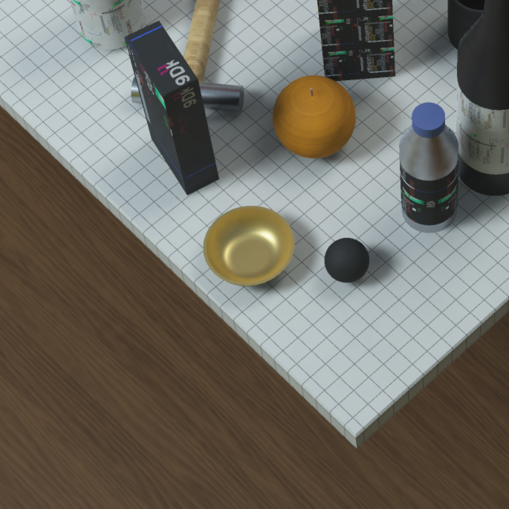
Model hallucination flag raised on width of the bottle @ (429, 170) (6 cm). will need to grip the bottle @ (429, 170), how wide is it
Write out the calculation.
Distance ≈ 156.7 cm
Edge pixels: (400, 167), (458, 167)
Apparent size = 458 - 400 = 58 px
Focal length ≈ 1700 px
Real size = distance * apparent size / focal length = 156.7 * 58 / 1700 = 5.3 cm
